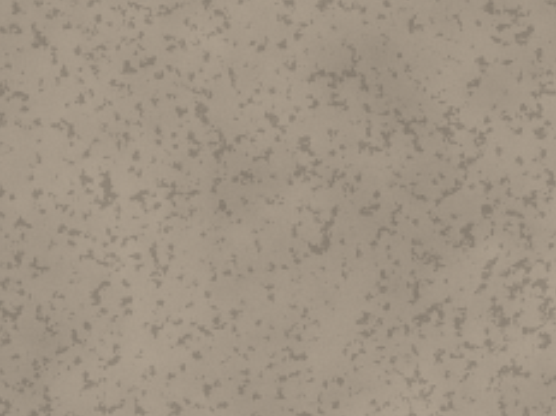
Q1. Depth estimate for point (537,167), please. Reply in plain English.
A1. Roughly 24.4cm from the viewpoint.

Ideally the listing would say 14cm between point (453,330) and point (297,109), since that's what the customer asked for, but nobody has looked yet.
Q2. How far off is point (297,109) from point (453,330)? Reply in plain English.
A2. Around 8.8cm.

